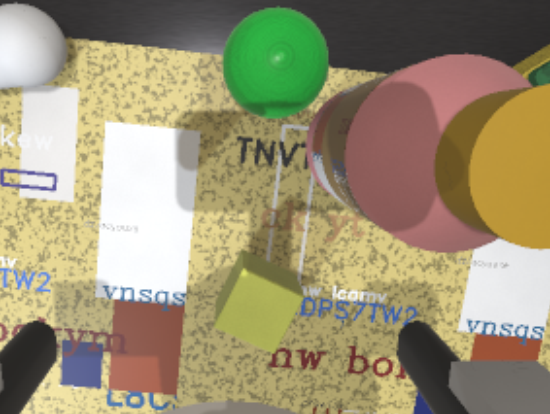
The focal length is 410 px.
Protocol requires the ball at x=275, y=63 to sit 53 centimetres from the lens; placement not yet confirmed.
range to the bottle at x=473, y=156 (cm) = 7.7
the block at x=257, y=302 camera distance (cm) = 16.4
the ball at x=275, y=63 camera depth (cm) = 13.6
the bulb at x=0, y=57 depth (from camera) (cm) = 13.5
